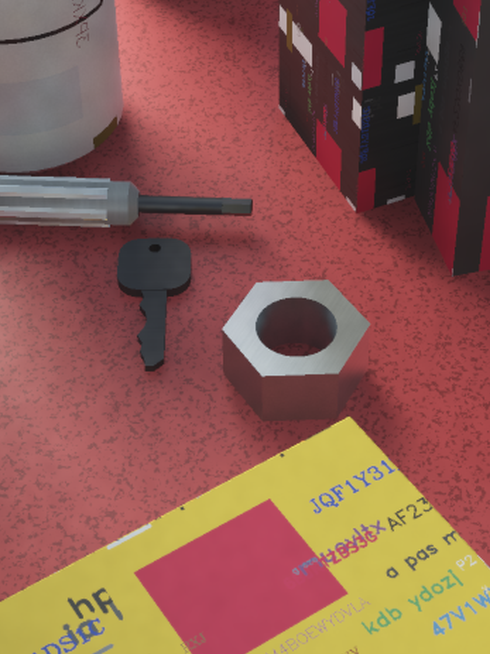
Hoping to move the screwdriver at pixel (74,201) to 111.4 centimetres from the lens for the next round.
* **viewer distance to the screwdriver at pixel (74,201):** 51.9 centimetres
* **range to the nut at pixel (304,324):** 48.4 centimetres
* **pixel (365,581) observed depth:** 35.6 centimetres
